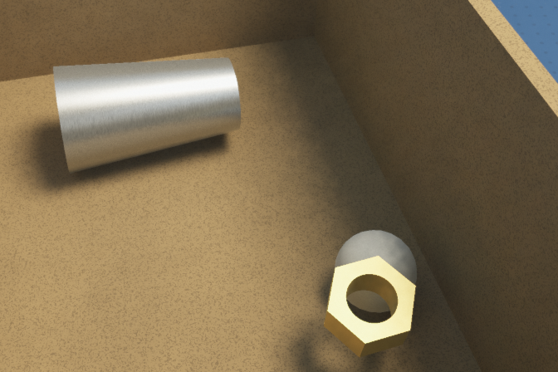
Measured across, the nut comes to 3.9 centimetres.
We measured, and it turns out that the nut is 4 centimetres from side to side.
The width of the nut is 4 centimetres.
